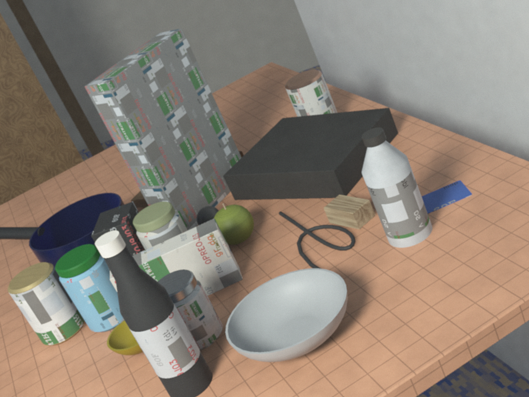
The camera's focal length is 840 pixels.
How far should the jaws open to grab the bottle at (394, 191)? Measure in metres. 0.064 meters
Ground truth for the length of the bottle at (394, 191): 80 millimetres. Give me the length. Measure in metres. 0.08 meters
